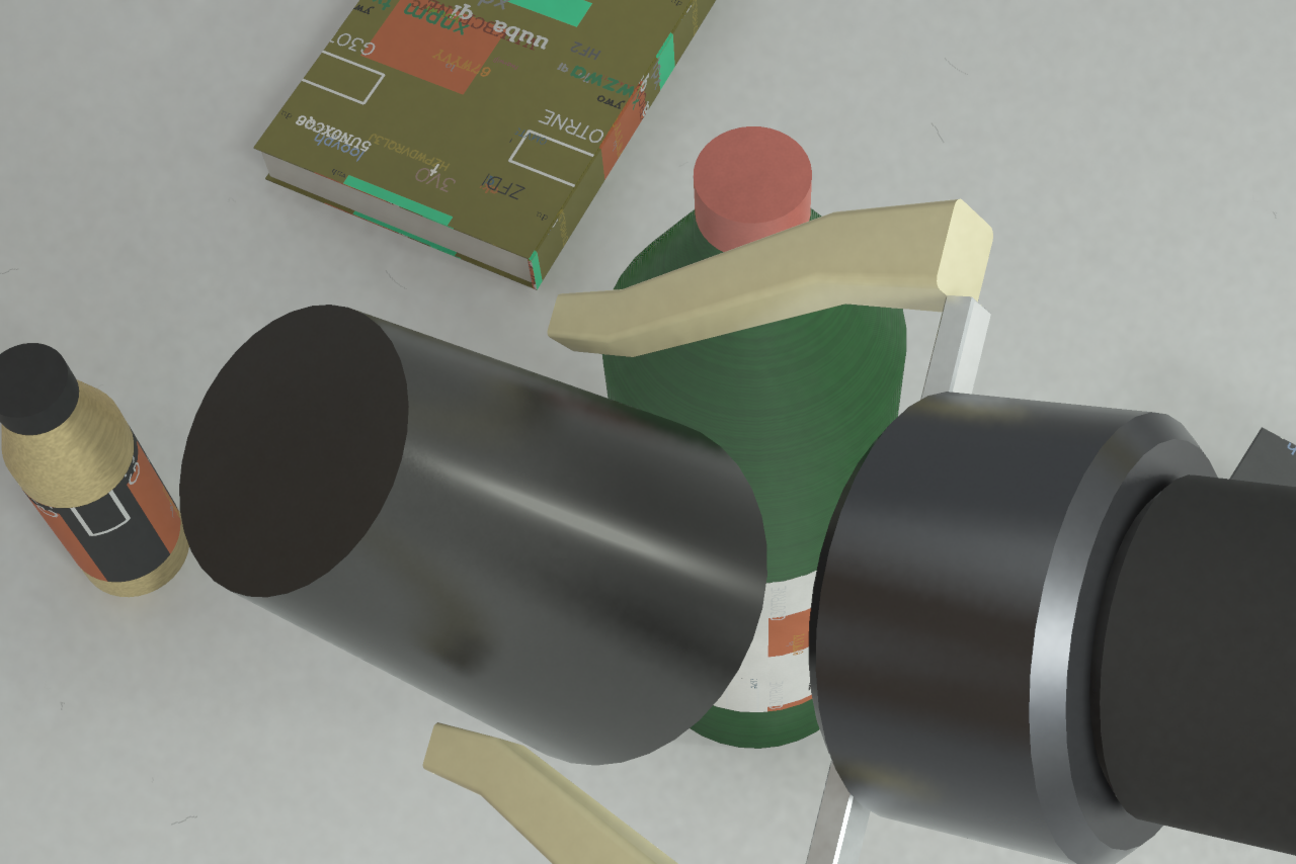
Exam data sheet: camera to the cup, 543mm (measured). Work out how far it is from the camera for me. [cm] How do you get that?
Depth = 54.3 cm (given)
There's nothing to calculate: the depth is 54.3 cm.
